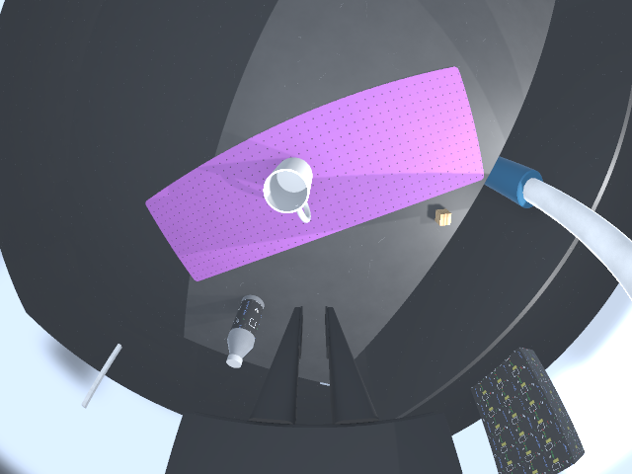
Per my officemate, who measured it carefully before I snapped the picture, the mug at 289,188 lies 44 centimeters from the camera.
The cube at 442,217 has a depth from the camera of 43.5 centimeters.
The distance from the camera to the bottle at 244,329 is 47.1 centimeters.
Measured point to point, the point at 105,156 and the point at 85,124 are 31.4 centimeters apart.
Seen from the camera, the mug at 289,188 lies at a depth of 44 centimeters.
